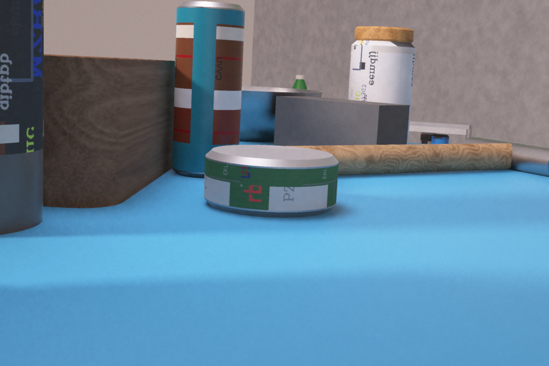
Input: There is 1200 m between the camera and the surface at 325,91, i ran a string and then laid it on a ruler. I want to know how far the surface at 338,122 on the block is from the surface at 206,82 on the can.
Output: approximately 0.22 m
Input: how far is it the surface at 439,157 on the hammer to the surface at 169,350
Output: approximately 0.485 m
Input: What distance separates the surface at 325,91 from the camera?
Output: I think there's been a mix-up: it looks like 5.034 m, not 1200 m.
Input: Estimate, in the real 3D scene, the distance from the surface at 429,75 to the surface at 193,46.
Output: approximately 3.745 m
